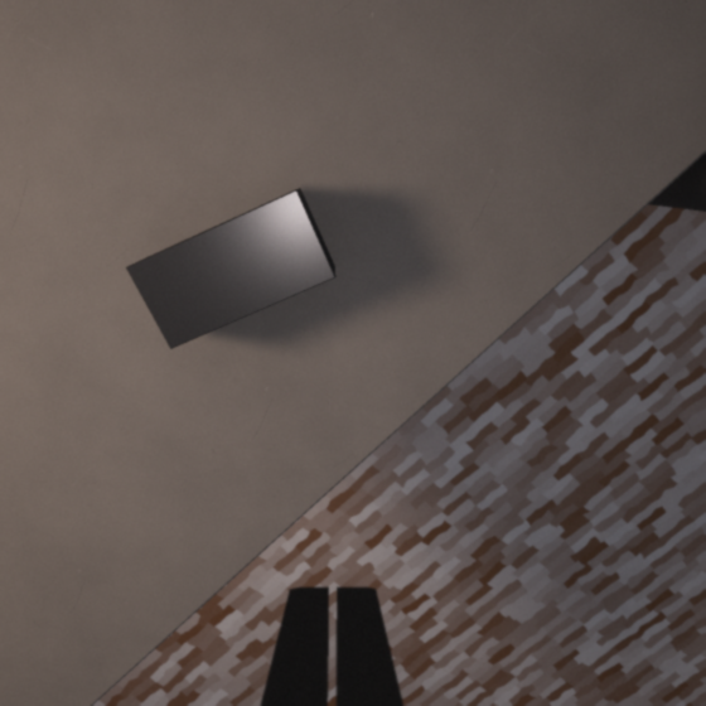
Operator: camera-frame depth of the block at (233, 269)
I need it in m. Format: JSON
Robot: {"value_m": 0.338}
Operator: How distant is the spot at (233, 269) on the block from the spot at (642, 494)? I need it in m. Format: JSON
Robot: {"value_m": 1.346}
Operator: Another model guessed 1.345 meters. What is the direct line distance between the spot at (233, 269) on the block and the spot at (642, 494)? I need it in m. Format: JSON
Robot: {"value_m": 1.346}
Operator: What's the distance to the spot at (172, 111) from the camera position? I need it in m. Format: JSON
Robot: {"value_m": 0.349}
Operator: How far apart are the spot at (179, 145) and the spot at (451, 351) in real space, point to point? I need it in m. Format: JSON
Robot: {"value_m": 0.209}
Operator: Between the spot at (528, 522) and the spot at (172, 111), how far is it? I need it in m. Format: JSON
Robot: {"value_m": 1.297}
